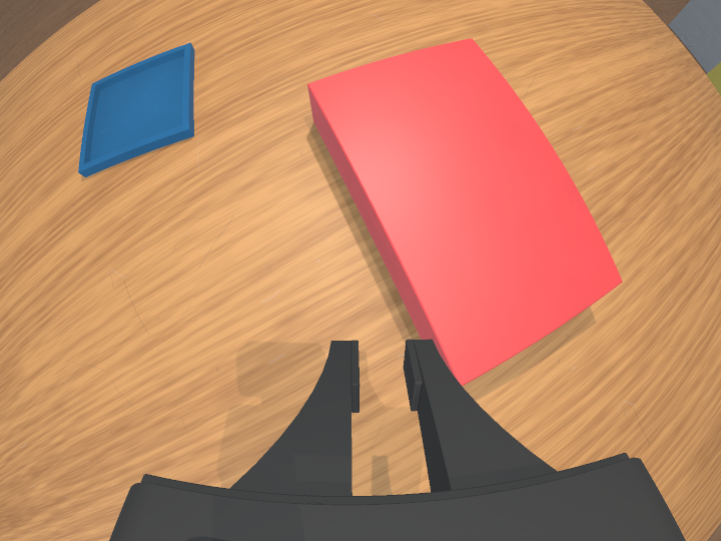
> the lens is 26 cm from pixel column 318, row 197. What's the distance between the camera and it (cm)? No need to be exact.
26 cm.
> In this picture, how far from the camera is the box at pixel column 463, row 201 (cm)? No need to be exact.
21 cm.
